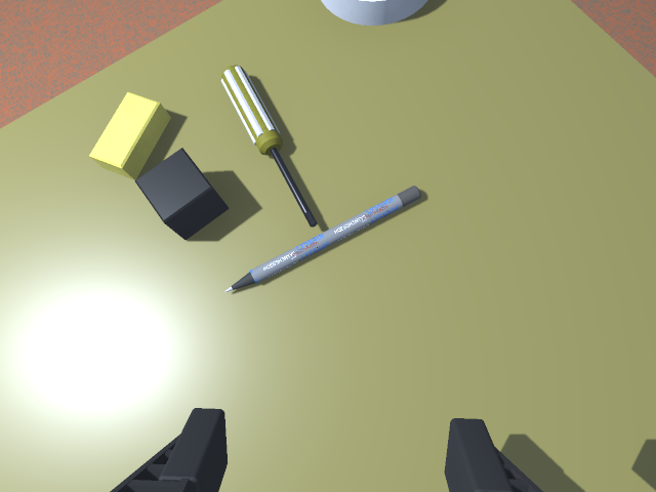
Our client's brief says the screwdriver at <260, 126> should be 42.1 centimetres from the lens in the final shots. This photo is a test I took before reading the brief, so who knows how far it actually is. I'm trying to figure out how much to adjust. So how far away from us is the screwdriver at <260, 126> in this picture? 32.6 centimetres
